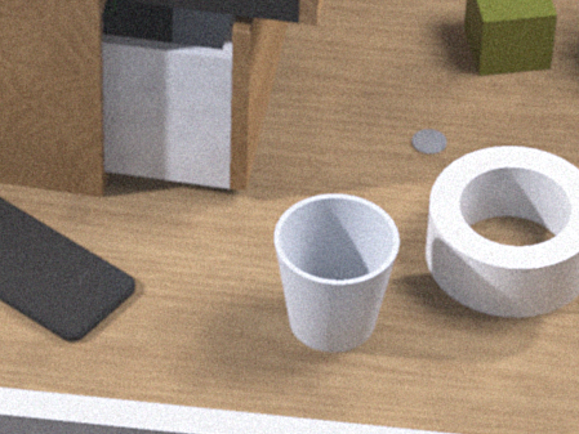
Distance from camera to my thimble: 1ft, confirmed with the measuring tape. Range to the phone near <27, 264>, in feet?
7.4
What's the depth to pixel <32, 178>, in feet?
7.6
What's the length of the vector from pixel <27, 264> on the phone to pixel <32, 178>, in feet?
0.3
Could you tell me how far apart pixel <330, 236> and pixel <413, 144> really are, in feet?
0.5
